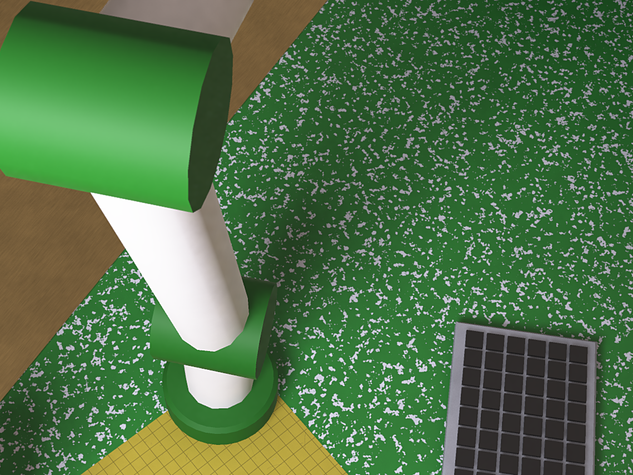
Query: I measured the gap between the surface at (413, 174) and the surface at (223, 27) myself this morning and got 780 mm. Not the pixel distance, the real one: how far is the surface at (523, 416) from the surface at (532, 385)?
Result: approximately 38 mm
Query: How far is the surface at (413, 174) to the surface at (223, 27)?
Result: 780 mm
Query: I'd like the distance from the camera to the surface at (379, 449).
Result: approximately 1238 mm
